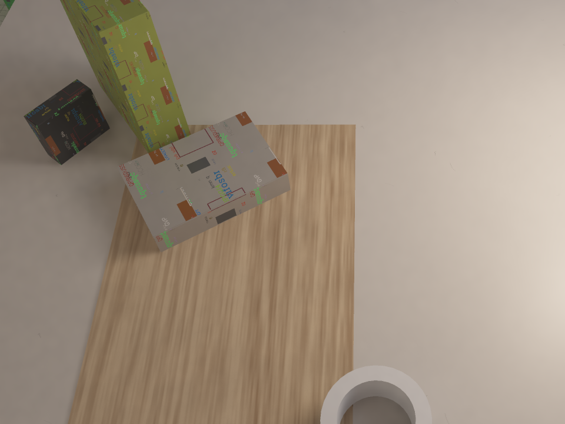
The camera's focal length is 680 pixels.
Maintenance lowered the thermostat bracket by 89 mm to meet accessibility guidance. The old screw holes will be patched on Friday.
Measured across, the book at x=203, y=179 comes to 173 mm.
